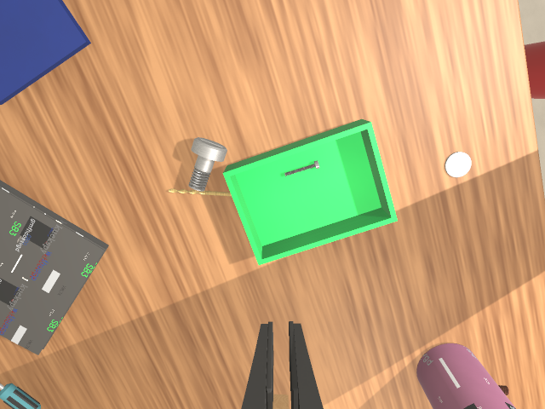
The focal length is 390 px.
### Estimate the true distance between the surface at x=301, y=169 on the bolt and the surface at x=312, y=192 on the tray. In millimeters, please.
27

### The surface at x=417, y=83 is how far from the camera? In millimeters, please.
344

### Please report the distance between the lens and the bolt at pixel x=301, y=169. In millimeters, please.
357

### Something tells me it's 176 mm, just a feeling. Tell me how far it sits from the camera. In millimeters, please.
357

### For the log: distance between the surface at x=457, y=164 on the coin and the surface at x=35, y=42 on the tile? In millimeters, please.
387

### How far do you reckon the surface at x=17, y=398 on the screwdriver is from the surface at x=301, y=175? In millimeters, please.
390

